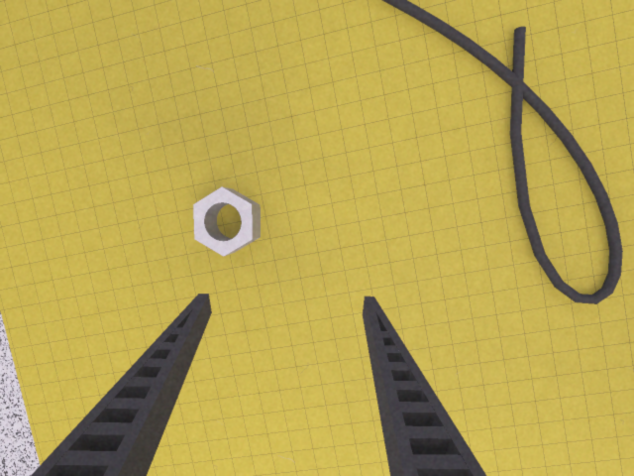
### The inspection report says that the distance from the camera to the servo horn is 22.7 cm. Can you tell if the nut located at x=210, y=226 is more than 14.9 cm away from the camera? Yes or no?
Yes

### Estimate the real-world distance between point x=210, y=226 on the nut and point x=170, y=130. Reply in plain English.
Estimated: 7.5 cm.

